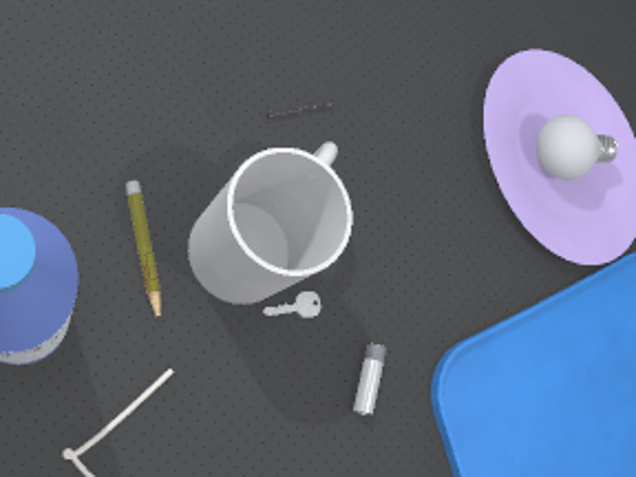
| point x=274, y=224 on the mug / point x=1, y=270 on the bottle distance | 0.268 m. |
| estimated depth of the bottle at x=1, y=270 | 0.235 m. |
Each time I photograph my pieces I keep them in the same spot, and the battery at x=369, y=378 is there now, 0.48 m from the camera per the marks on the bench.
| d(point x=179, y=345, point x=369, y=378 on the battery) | 0.139 m. |
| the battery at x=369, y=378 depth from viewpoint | 0.48 m. |
